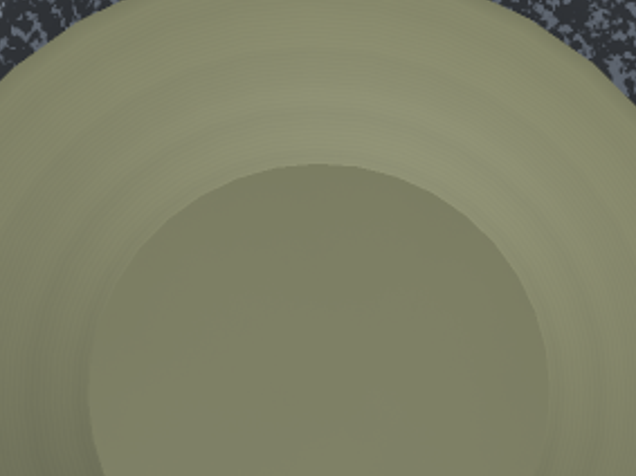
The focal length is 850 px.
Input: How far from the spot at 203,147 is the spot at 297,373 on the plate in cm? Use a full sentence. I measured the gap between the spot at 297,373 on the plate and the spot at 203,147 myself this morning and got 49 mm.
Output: The Euclidean distance from the spot at 297,373 on the plate to the spot at 203,147 measures 4.9 centimetres.
